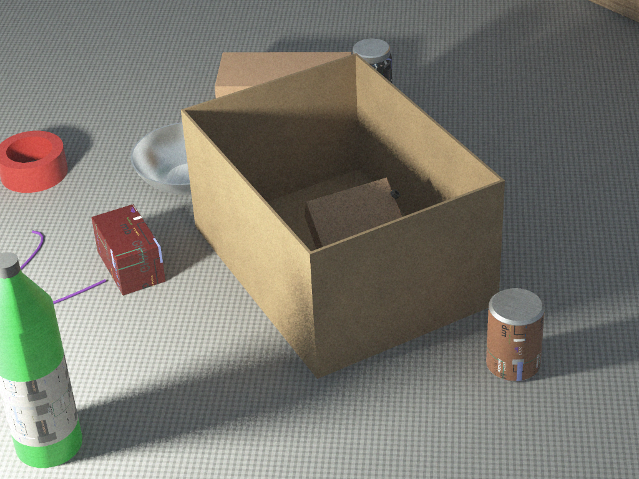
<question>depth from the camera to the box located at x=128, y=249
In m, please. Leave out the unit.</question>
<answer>1.99</answer>
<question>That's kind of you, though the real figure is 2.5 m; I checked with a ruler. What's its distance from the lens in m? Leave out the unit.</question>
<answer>2.5</answer>
